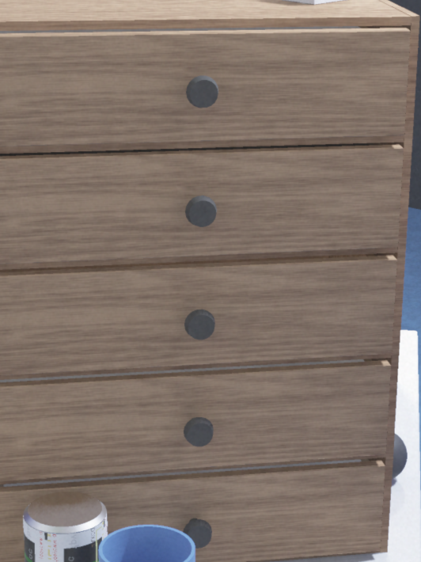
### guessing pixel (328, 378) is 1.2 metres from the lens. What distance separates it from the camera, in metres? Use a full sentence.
The distance from the camera to pixel (328, 378) is 1.34 metres.

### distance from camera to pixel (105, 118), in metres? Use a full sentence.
Pixel (105, 118) has a depth from the camera of 1.22 metres.

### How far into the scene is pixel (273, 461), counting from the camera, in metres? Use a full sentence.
In camera coordinates, pixel (273, 461) has a depth of 1.36 metres.

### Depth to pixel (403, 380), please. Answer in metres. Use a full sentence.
Pixel (403, 380) has a depth from the camera of 1.84 metres.

